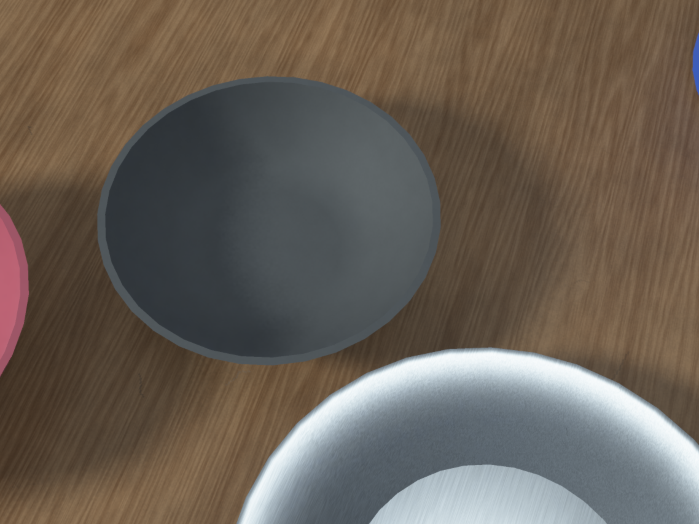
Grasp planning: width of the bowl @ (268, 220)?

12.9 cm

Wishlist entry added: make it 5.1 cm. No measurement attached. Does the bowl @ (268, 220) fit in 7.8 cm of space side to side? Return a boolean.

False

